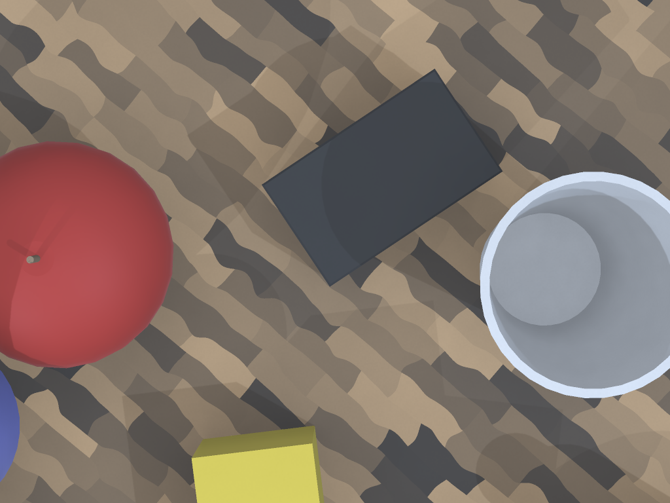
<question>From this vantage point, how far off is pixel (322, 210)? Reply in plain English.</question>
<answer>51.4 centimeters from the camera.</answer>
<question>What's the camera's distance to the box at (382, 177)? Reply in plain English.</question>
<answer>It's about 51.4 centimeters away.</answer>
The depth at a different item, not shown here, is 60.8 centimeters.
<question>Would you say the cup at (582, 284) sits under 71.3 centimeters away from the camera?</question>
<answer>yep</answer>
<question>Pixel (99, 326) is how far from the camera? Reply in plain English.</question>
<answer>49.4 centimeters, roughly.</answer>
